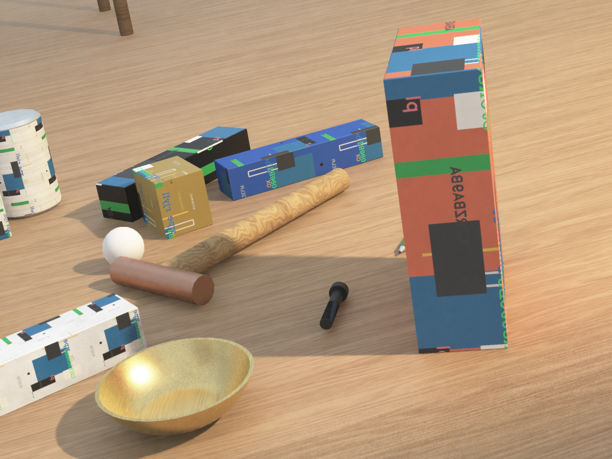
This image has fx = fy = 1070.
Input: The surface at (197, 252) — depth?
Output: 97.3 centimeters
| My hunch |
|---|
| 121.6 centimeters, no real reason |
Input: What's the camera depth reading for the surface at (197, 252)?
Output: 97.3 centimeters
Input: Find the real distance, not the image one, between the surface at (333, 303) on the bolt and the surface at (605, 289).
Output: 21.3 centimeters
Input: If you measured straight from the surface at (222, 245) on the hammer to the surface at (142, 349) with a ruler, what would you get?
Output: 17 centimeters
